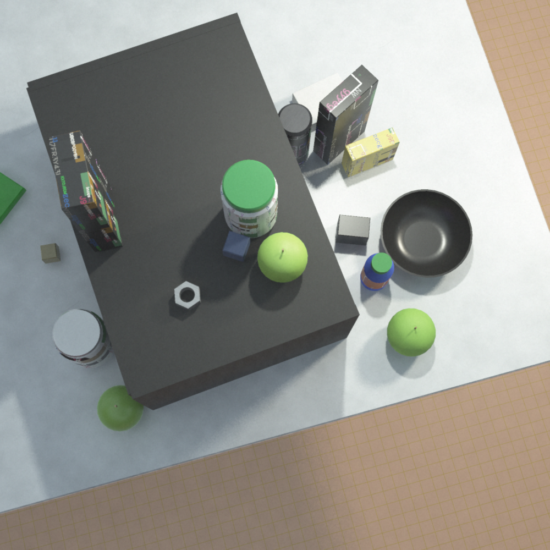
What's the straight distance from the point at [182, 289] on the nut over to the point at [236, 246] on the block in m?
I get 0.092 m.
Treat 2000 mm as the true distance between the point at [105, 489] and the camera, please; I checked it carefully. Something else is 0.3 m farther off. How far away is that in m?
It works out to 2.3 m.
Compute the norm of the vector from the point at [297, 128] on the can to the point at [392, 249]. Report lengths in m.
I get 0.249 m.
